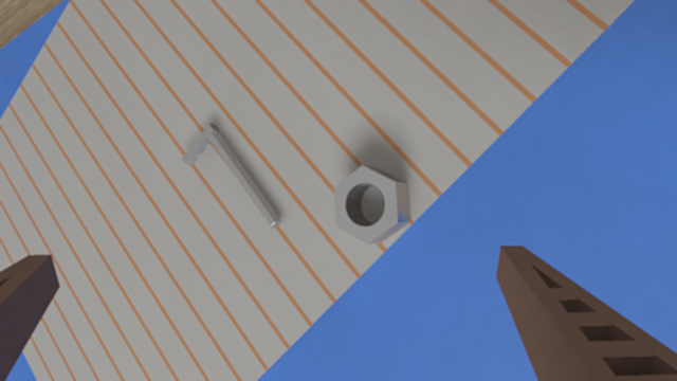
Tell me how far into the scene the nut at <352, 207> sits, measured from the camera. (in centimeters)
approximately 21.5 centimetres
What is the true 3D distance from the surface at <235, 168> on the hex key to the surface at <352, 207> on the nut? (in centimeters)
approximately 6.2 centimetres
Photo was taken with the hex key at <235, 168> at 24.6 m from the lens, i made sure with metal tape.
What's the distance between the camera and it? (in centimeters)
Roughly 24.6 centimetres. The 24.6 m figure must have the wrong number or unit.
